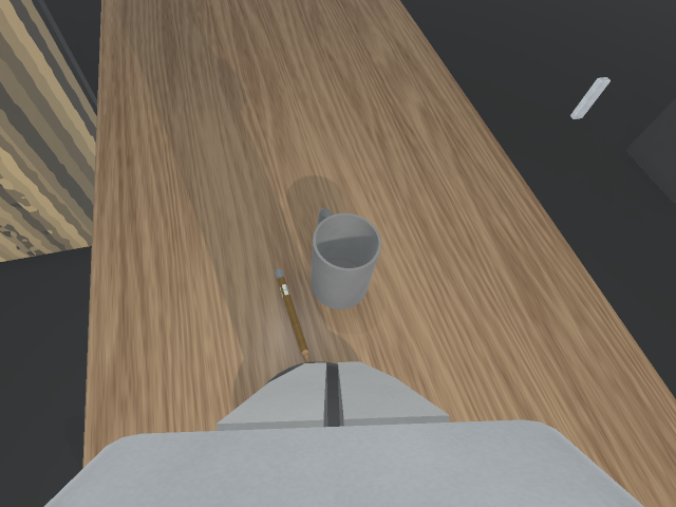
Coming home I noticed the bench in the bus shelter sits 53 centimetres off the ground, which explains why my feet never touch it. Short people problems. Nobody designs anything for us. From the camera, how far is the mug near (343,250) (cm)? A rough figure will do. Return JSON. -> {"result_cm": 50}
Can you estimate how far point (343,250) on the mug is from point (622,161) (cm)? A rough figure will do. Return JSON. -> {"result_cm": 198}
